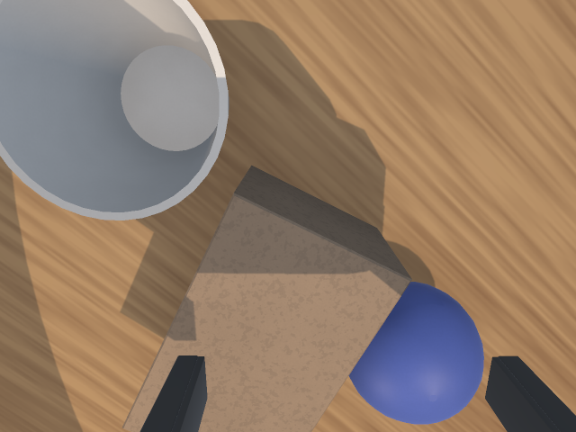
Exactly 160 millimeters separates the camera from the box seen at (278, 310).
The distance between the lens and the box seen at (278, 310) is 160 millimeters.
